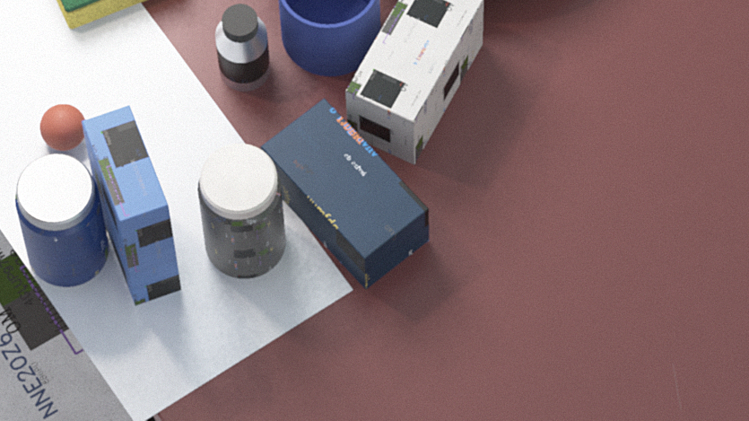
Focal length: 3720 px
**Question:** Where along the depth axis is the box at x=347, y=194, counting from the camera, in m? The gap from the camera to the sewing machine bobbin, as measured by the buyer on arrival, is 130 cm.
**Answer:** About 3.03 metres

